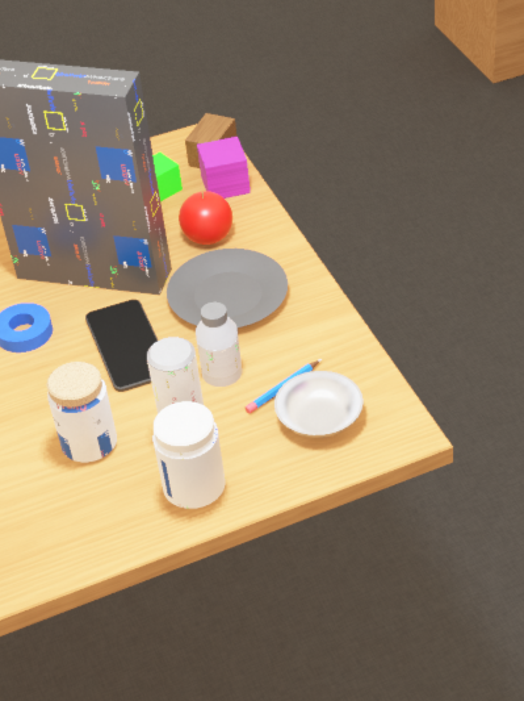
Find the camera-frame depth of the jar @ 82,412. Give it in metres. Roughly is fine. 1.5
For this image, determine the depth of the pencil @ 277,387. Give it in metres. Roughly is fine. 1.6
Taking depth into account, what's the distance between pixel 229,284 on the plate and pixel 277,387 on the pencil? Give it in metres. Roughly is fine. 0.2
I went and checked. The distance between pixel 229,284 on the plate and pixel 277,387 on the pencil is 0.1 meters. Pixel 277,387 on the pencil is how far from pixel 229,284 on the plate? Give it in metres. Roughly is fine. 0.1
